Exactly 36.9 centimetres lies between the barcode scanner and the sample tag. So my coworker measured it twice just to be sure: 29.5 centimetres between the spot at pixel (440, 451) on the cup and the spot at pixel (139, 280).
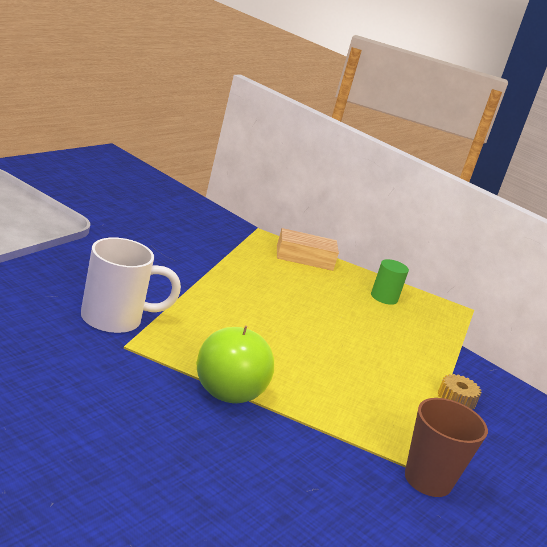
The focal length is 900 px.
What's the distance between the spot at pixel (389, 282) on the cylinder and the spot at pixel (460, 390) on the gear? About 18.2 centimetres
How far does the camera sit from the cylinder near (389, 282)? About 97.8 centimetres
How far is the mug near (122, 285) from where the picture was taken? About 78.3 centimetres
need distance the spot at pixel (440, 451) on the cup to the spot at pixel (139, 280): 29.5 centimetres
